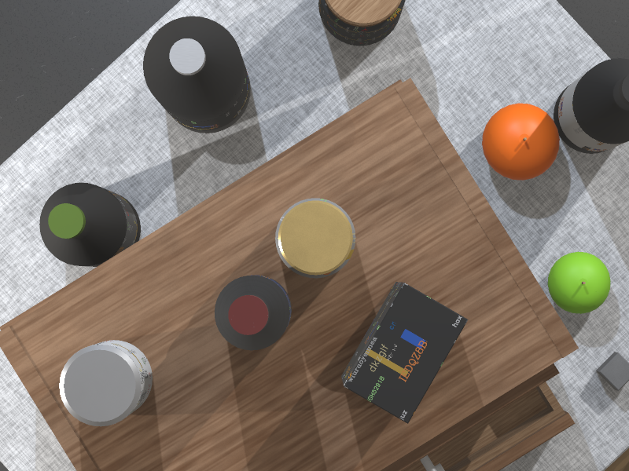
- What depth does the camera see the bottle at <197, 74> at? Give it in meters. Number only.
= 1.74
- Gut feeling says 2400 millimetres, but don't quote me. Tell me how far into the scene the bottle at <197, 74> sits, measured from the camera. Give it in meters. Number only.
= 1.74
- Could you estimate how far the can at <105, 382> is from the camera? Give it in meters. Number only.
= 1.63
